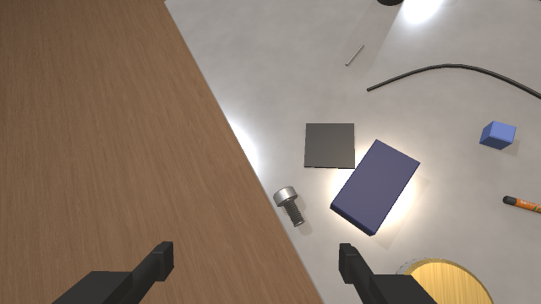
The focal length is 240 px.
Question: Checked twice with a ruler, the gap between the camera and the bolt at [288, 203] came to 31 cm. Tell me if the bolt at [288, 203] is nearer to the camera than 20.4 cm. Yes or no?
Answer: No.

